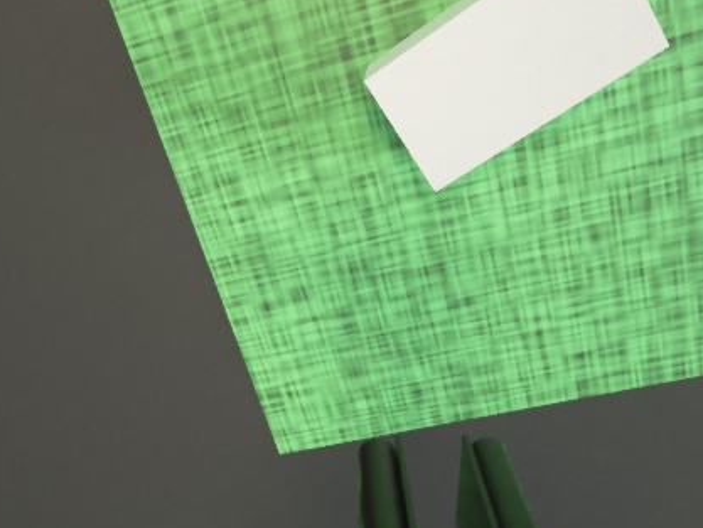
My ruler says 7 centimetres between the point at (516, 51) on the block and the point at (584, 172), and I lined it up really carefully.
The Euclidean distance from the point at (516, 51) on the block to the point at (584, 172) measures 7 centimetres.
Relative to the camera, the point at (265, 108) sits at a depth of 21 centimetres.
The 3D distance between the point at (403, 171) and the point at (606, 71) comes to 7 centimetres.
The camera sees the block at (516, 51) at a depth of 15 centimetres.
